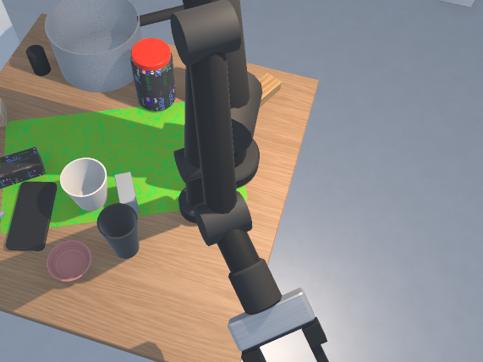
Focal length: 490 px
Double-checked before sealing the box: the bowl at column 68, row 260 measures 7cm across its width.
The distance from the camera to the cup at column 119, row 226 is 81cm.
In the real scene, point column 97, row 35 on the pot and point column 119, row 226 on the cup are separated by 49cm, point to point.
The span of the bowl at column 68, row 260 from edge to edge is 7cm.
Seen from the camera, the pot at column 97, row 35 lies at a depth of 107cm.
